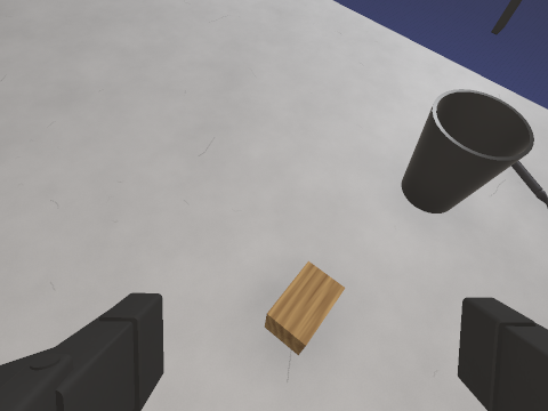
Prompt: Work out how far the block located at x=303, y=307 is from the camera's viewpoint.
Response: Close to 20.4 cm.

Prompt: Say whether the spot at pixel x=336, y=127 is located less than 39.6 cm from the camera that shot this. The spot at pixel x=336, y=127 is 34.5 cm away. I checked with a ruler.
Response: Yes.

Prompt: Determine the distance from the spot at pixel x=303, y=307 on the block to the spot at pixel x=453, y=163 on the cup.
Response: 14.9 cm

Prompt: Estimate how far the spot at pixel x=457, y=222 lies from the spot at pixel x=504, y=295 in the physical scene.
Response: I get 6.9 cm.

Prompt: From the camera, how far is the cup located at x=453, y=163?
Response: 23.2 cm from the camera.

